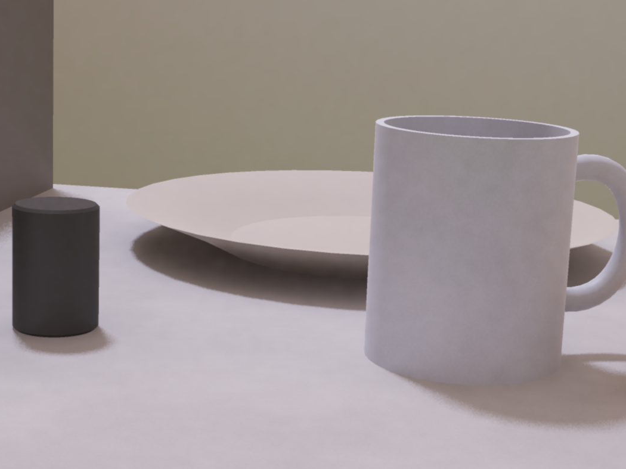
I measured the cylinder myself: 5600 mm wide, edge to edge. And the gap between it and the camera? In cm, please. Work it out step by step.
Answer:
5600 mm can't be right, so I'll go by the picture.
Actual span ≈ 3.3 cm
Endpoints: (12, 266), (99, 266)
Span in pixels = 99 - 12 = 87 px
Focal length ≈ 1290 px
Distance from the camera = focal length × actual span / span in pixels = 1290 × 3.3 / 87 = 48.9 cm
